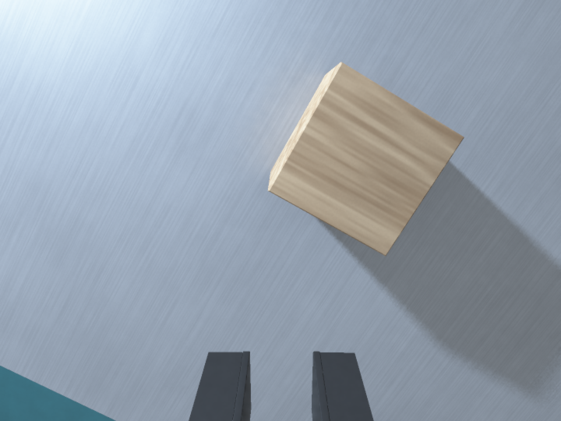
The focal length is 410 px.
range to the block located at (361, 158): 16.7 centimeters.
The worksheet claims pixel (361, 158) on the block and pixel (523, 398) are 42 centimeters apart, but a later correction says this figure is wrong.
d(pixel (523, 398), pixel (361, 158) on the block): 20.9 centimeters.
